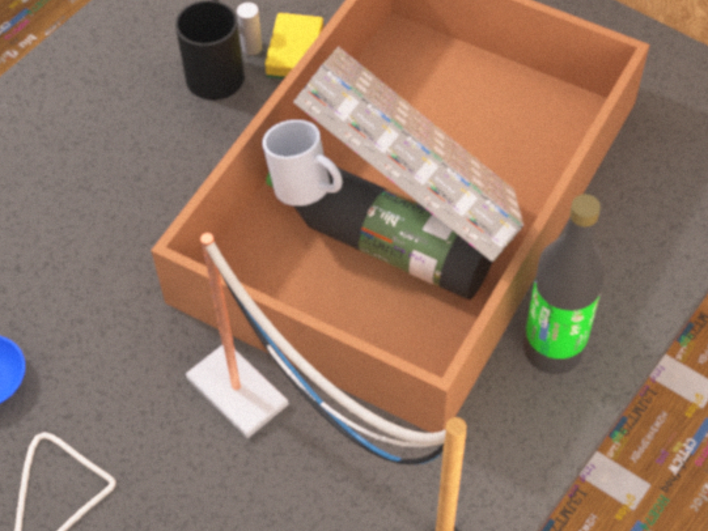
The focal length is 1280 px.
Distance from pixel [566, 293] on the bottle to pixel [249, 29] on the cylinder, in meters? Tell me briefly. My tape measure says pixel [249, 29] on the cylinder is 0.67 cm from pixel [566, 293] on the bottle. Roughly 0.67 metres. The 0.67 cm figure must have the wrong number or unit.
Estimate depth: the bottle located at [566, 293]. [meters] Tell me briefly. 1.43 metres from the camera.
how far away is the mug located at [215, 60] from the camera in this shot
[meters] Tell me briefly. Somewhere near 1.77 metres.
